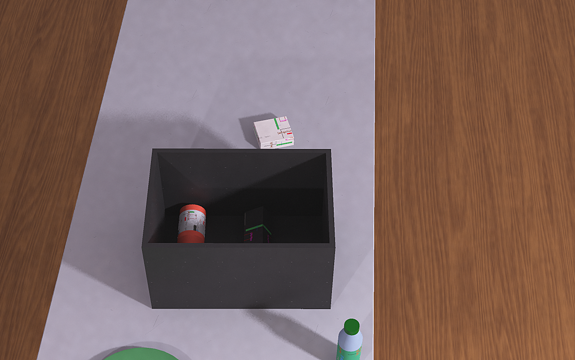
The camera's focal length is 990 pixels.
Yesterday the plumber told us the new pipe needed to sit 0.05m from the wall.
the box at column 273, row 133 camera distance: 2.4m.
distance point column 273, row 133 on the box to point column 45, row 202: 1.21m.
